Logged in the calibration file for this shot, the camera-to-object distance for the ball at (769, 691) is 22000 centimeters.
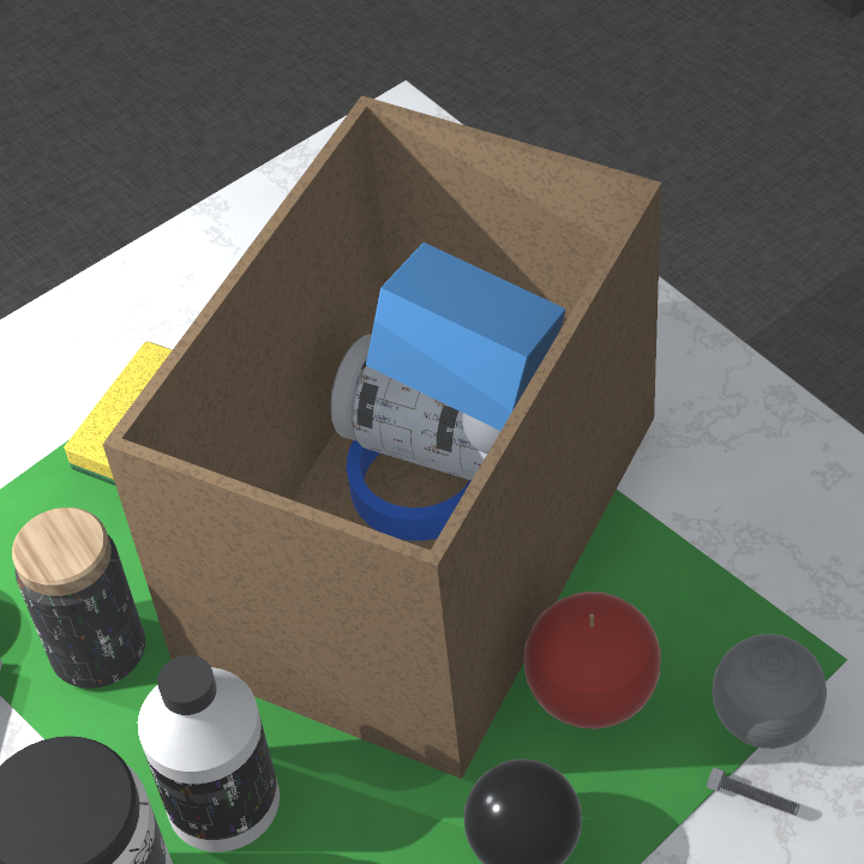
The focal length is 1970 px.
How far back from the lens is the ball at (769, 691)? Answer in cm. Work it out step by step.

22000 centimeters can't be right, so I'll go by the picture.
Actual size ≈ 6.5 cm
Edges: (729, 651), (809, 731)
Size in the image = √((809 - 729)² + (731 - 651)²) = 113 px
Distance from the camera = focal length × actual size / size in the image = 1970 × 6.5 / 113 = 113.3 cm
